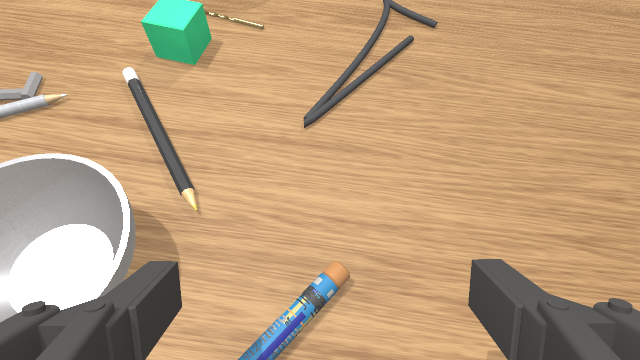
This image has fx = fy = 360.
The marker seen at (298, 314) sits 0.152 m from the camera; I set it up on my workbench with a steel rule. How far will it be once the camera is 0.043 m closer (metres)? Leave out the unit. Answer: 0.109
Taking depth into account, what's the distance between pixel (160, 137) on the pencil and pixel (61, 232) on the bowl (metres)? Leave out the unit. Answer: 0.067
